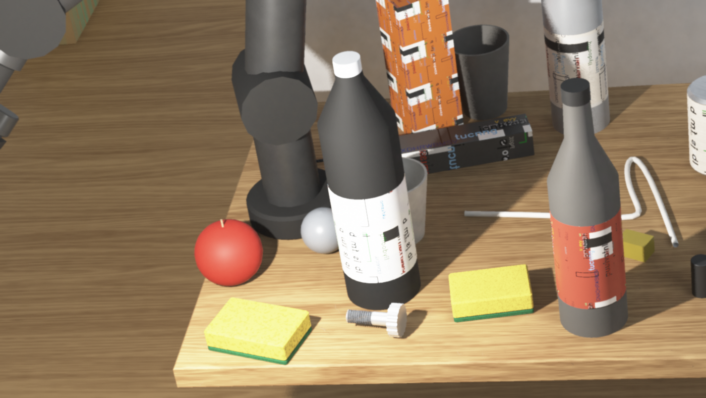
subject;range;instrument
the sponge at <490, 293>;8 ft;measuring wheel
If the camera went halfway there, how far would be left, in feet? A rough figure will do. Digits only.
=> 4
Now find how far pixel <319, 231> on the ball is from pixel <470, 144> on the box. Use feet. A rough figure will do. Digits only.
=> 1
